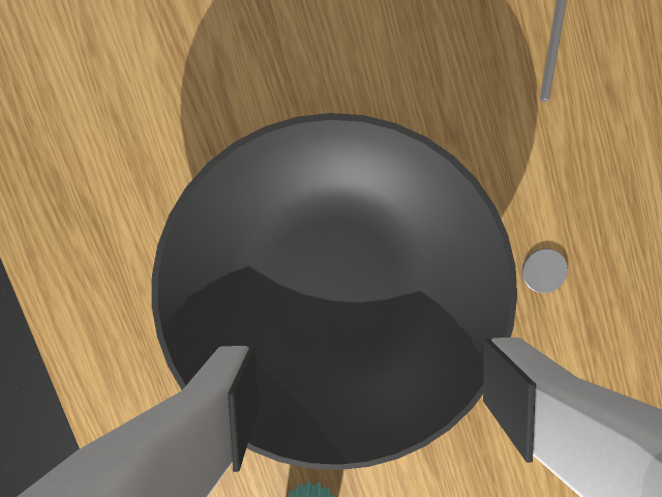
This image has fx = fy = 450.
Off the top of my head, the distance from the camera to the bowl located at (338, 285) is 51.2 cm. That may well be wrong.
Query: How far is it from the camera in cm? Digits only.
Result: 24.9
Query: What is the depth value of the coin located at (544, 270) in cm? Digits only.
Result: 25
